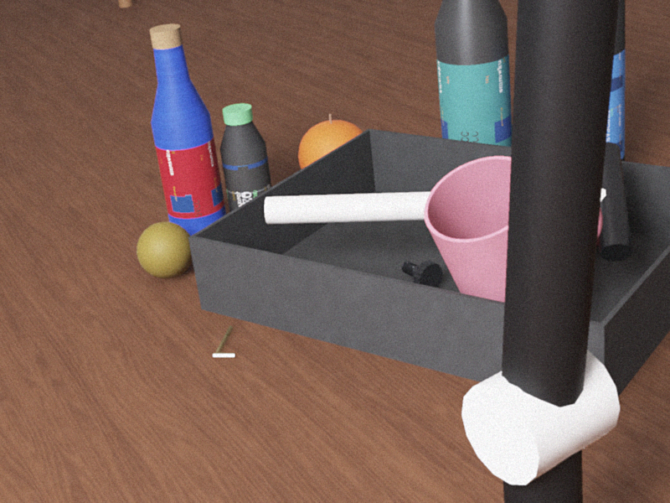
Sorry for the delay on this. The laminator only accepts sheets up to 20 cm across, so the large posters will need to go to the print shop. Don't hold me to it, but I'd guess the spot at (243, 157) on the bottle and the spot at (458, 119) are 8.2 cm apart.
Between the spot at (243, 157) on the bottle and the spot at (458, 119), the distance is 23.1 cm.
